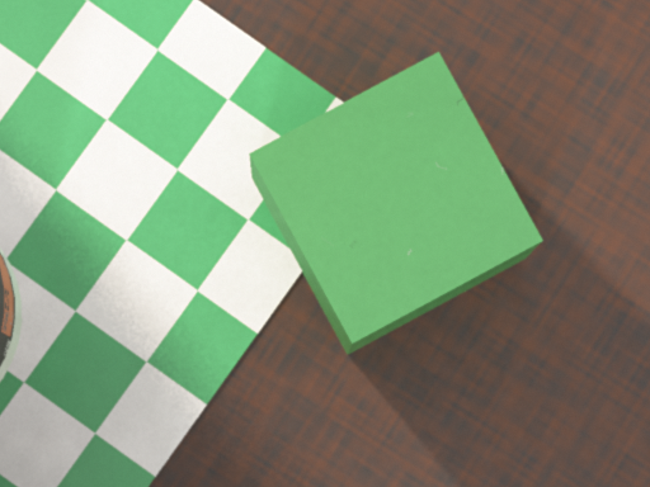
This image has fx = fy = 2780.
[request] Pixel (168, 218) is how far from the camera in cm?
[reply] 57 cm
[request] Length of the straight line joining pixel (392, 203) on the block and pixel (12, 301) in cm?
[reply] 7.9 cm
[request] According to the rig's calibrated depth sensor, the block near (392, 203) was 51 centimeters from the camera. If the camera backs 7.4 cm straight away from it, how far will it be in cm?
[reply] 58.4 cm
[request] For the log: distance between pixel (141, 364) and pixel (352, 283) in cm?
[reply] 5.8 cm
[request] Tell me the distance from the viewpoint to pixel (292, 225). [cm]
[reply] 50.9 cm
